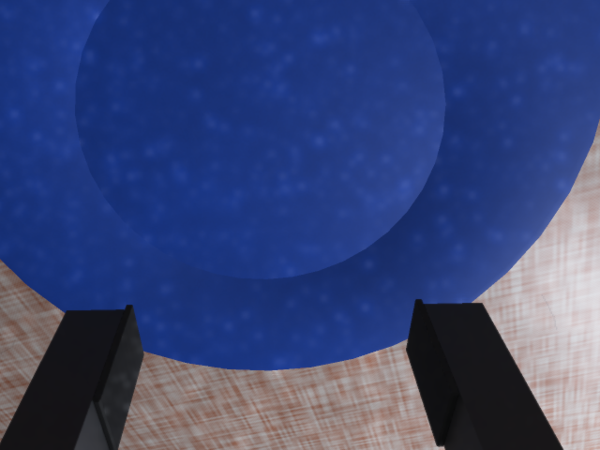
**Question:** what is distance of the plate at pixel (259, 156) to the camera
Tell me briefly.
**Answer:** 194 mm.

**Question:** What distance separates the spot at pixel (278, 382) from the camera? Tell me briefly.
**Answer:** I'd say 278 mm.

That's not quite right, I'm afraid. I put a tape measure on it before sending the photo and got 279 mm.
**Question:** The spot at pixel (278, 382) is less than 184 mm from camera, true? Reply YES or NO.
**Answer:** NO

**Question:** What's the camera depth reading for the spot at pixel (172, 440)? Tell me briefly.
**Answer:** 305 mm.

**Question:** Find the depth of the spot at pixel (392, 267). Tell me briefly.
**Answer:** The depth is 224 mm.

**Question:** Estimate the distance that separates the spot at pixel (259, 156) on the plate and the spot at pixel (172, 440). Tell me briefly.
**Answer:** 210 mm

